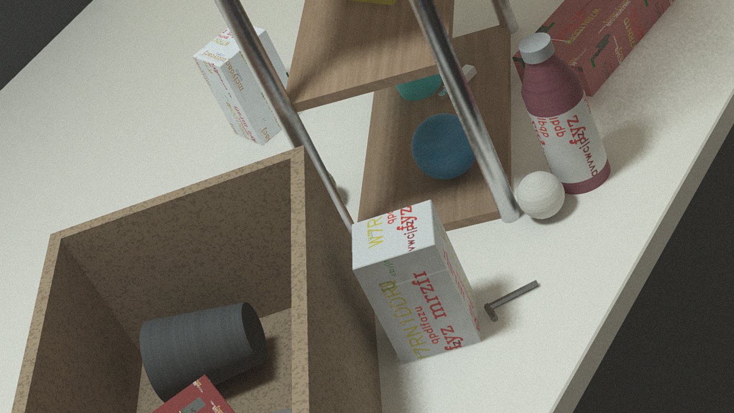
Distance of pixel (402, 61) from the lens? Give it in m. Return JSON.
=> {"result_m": 1.221}
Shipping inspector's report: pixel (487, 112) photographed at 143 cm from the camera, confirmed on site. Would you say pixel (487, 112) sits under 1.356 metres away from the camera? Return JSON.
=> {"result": false}
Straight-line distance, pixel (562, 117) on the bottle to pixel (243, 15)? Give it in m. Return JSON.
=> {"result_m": 0.306}
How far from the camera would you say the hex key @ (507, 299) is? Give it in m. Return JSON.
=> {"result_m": 1.213}
